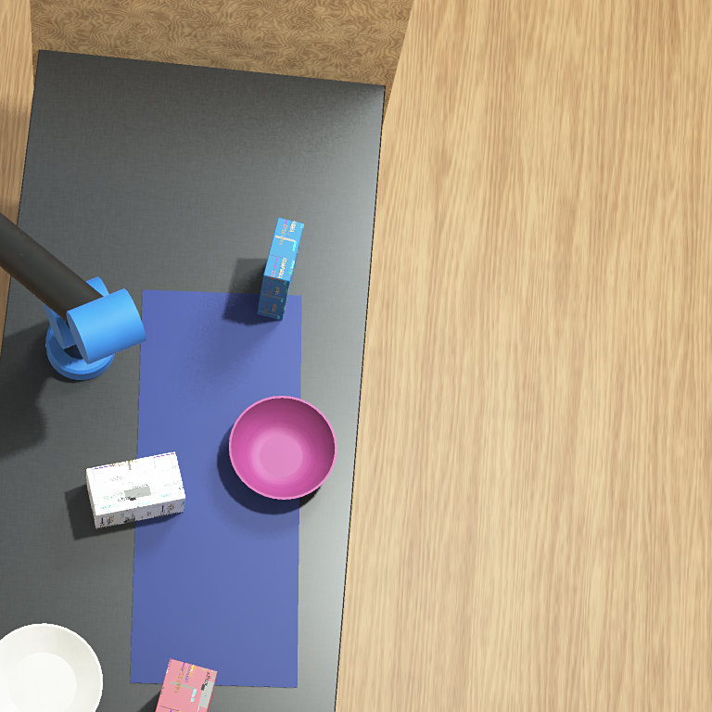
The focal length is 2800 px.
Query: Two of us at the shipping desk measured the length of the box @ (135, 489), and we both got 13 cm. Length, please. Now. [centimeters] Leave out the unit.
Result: 13
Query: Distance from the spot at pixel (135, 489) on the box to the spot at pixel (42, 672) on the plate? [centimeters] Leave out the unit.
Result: 29
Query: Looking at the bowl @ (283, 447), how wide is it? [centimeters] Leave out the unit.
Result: 15
